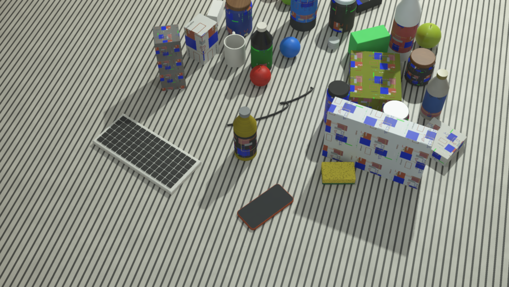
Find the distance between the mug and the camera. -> 206 cm
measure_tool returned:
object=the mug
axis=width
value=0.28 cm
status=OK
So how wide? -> I think there's been a mix-up: it looks like 6 cm, not 0.28 cm.
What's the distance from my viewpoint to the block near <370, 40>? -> 207 cm
